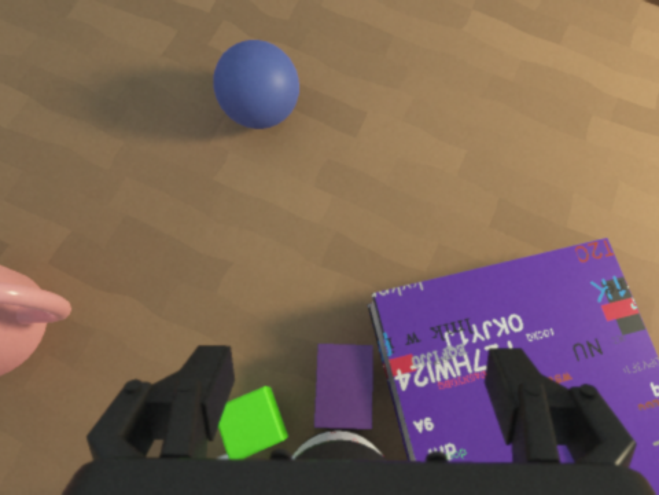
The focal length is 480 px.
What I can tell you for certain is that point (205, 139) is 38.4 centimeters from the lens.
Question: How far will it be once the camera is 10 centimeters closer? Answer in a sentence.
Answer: Going by the figure you gave, it's 28.4 centimeters.

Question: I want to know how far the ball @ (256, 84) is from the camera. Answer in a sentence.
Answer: The depth is 33.2 centimeters.

